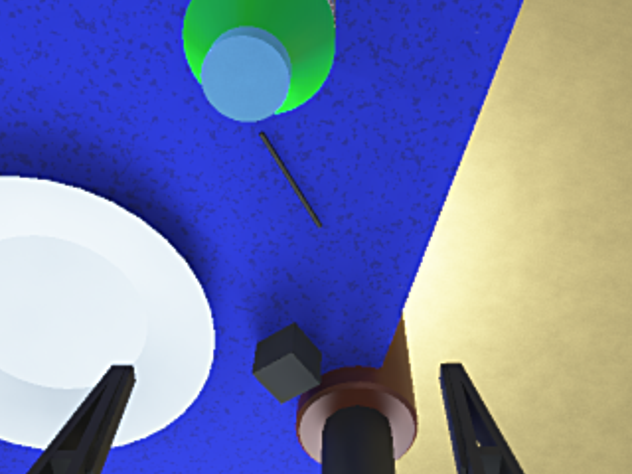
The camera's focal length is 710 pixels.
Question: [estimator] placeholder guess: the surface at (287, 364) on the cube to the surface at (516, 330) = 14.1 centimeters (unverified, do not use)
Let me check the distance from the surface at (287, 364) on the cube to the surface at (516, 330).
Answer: I get 129.1 centimeters.

